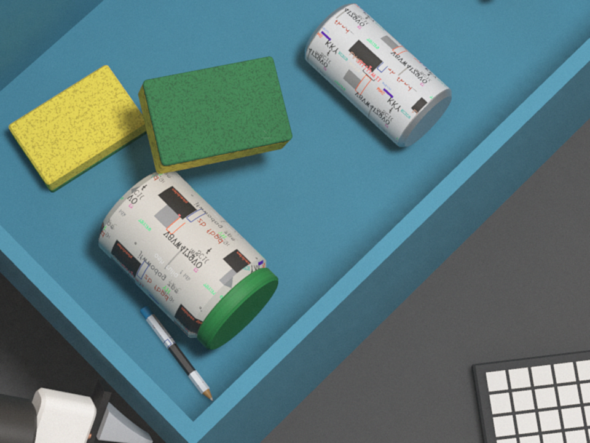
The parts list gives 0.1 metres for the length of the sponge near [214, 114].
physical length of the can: 0.1 metres
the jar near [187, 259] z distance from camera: 1.1 metres
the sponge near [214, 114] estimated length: 0.1 metres
